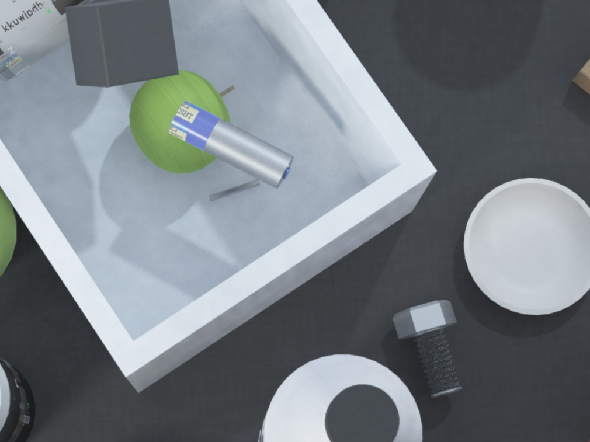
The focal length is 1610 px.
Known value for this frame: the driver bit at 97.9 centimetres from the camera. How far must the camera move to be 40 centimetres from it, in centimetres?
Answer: 57.9
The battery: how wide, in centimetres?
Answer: 2.1
